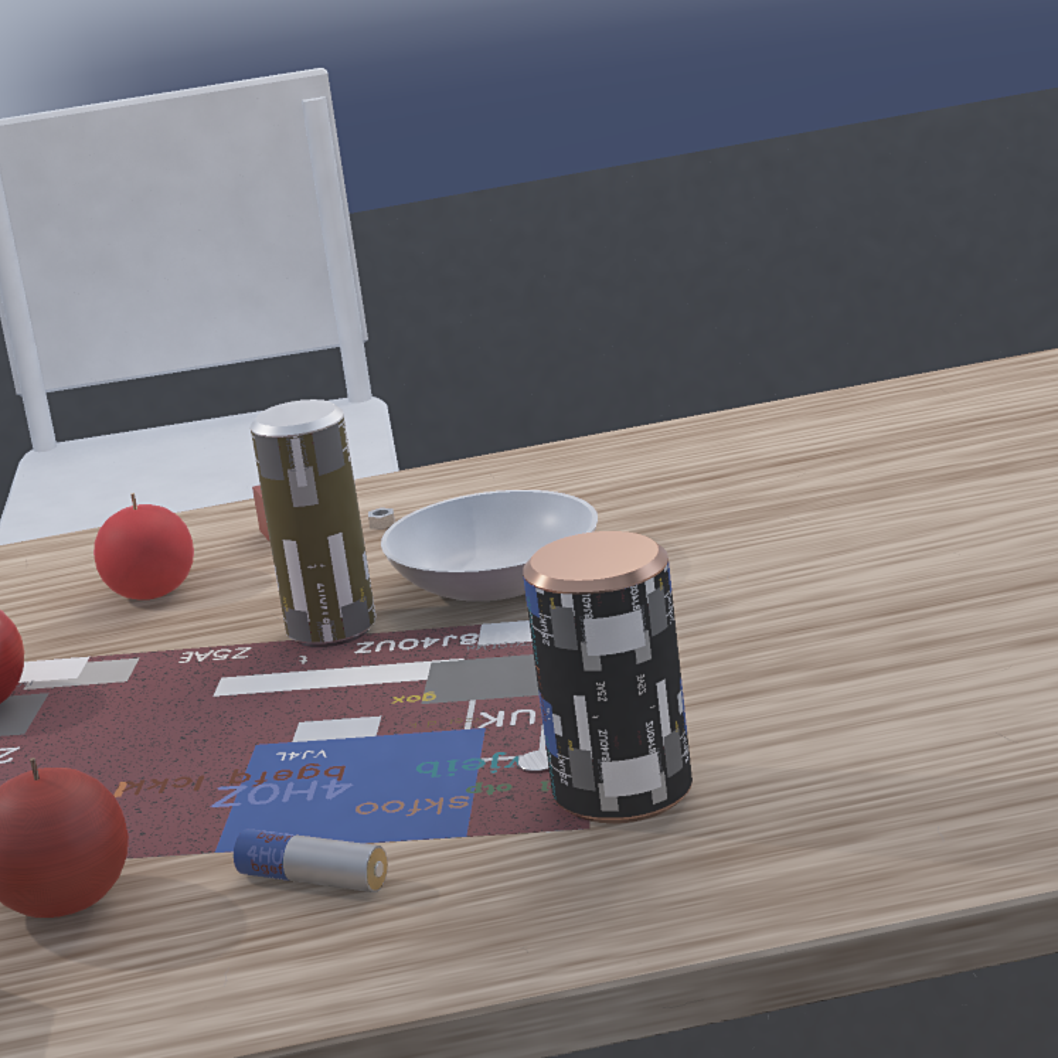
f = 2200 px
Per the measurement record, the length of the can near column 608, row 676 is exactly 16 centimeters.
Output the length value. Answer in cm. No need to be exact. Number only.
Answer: 16
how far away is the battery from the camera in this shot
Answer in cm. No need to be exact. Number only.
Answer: 120
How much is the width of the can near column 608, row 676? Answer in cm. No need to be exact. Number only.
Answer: 8
